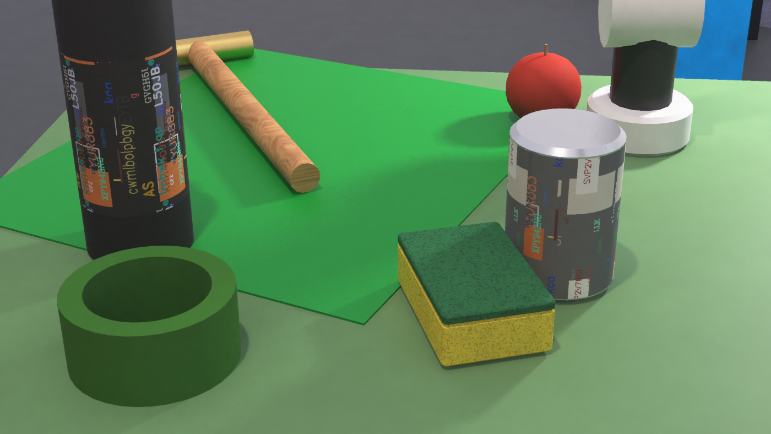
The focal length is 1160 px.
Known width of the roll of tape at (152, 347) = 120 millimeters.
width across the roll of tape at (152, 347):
120 millimeters
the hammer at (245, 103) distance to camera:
1200 millimeters
